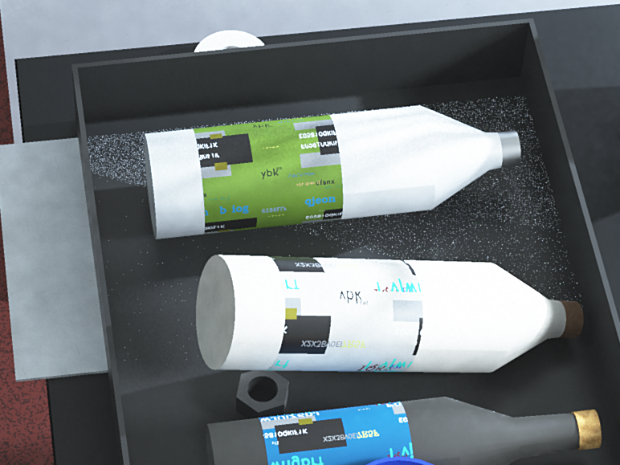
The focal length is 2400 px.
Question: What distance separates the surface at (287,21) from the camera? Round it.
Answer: 8ft.

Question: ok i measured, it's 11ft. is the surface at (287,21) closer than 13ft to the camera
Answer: Yes.

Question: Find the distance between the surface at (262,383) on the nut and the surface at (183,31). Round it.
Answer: 3ft.

